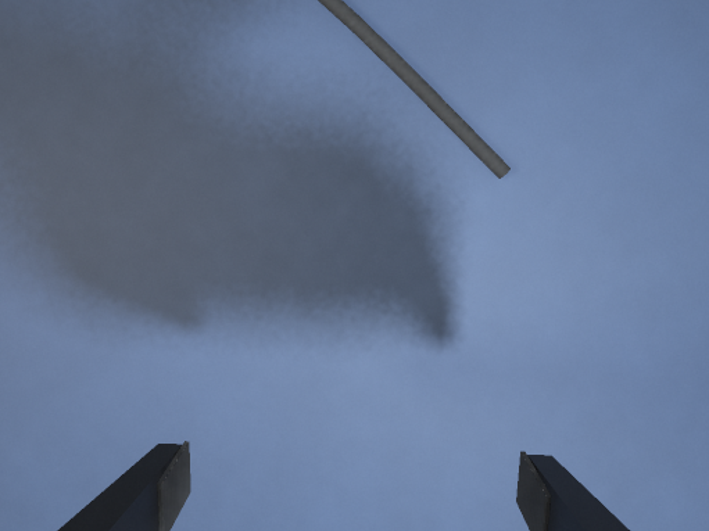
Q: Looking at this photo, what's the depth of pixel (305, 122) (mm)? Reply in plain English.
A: Close to 180 millimeters.
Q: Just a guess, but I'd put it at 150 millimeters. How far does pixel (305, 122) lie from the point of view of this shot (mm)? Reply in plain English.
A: 180 millimeters from the camera.
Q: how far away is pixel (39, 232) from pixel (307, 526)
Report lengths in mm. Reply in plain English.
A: It comes to 174 millimeters.
